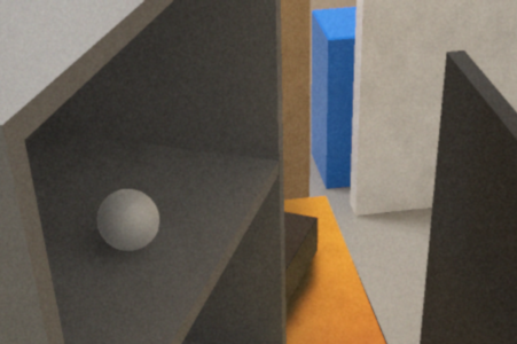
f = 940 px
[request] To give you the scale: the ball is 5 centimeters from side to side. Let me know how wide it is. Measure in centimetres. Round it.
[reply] 5 centimeters
